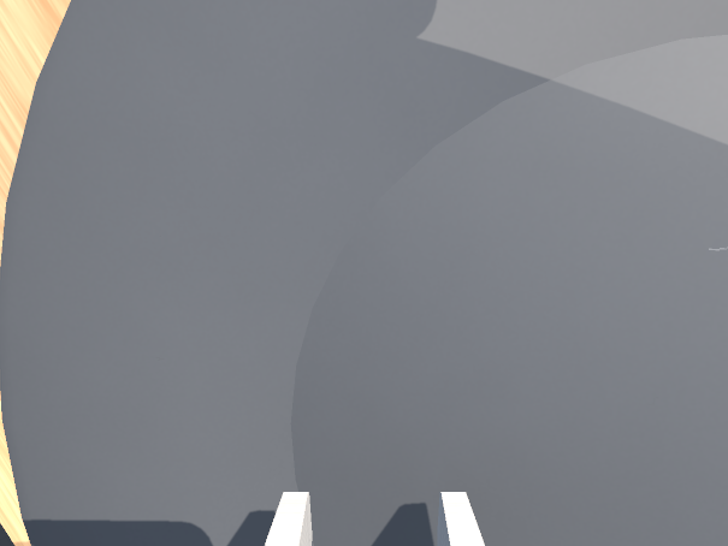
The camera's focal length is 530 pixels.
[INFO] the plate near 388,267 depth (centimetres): 8.8
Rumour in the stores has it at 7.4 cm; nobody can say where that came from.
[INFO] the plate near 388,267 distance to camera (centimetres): 8.8
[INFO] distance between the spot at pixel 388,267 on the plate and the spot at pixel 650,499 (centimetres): 5.5
